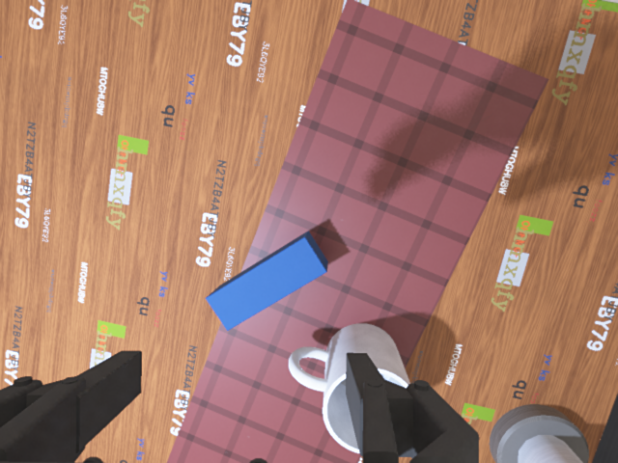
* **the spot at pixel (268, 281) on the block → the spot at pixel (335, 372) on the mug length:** 3.9in
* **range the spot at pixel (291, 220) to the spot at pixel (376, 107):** 5.5in
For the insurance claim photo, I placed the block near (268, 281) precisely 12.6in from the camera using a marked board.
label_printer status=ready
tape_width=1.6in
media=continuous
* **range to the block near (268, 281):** 12.6in
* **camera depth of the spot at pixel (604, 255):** 13.3in
